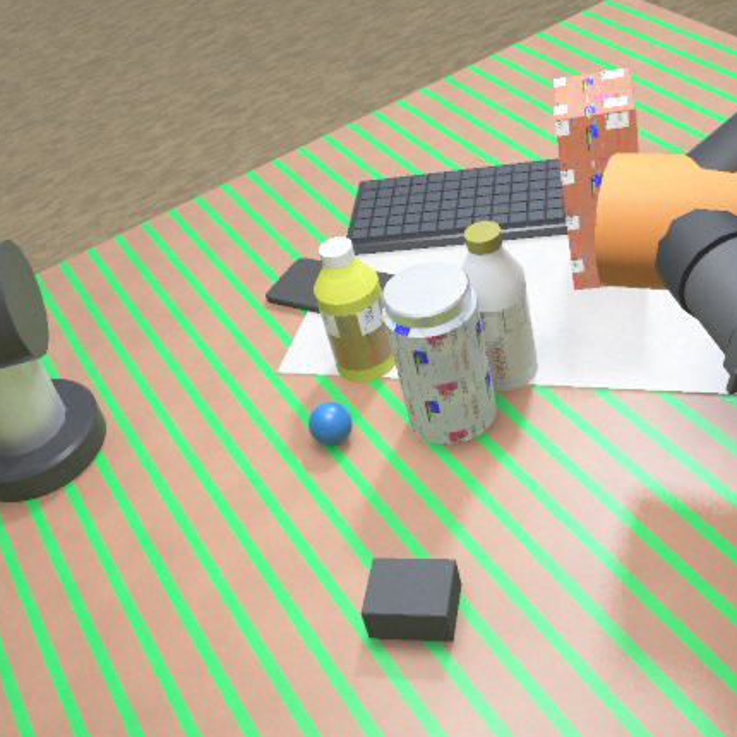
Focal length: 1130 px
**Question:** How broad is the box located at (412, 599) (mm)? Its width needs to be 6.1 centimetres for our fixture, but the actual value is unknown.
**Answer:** 70

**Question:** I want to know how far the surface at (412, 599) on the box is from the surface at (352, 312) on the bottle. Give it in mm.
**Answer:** 292

